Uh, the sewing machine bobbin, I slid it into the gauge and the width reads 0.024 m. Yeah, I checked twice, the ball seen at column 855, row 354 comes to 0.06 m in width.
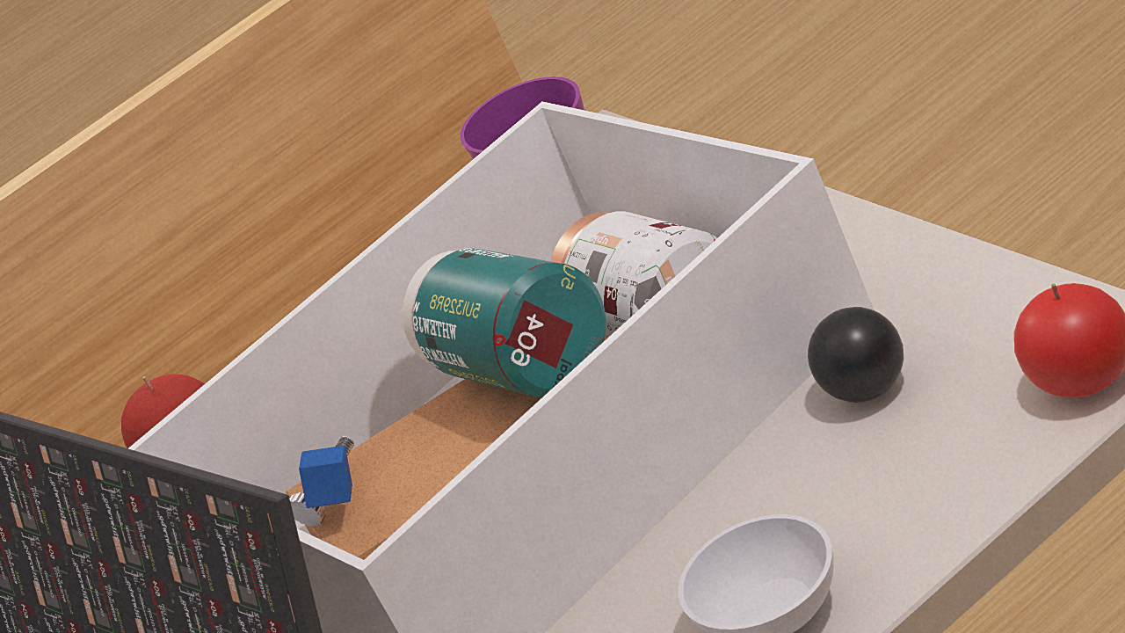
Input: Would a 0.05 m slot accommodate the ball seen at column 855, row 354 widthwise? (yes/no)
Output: no
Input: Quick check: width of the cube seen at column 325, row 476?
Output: 0.03 m
